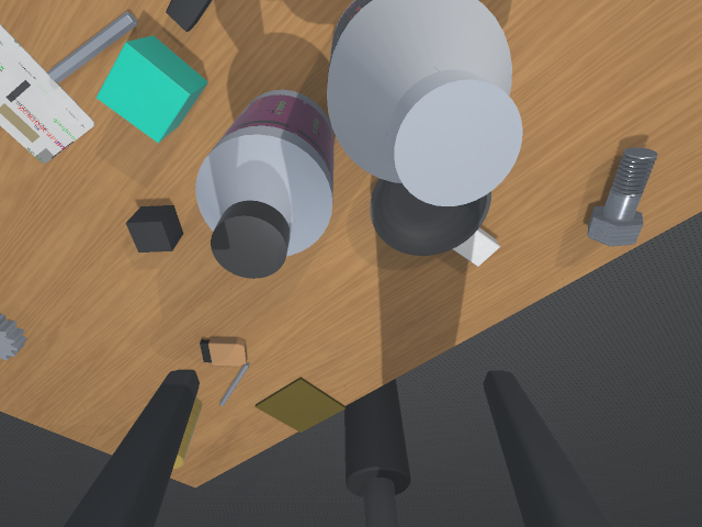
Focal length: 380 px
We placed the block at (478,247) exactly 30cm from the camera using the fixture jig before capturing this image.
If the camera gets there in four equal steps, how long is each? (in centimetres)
That would be 7.5cm.
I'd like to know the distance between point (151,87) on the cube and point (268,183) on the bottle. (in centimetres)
It comes to 10.6cm.
